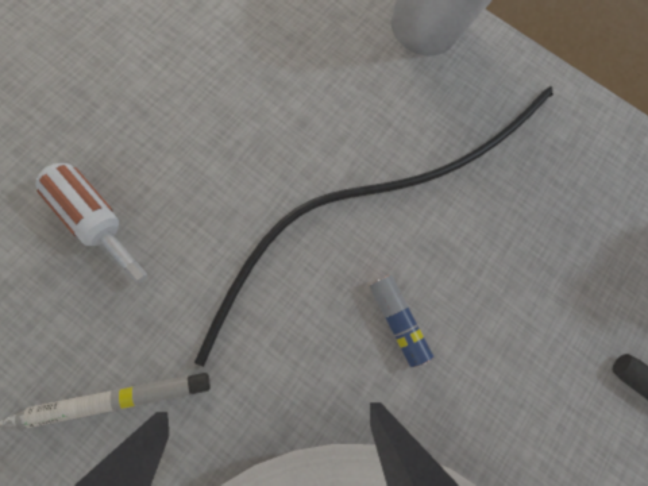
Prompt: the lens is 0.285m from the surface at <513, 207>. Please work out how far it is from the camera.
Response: 0.285m

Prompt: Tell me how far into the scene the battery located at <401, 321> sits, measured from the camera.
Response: about 0.24m

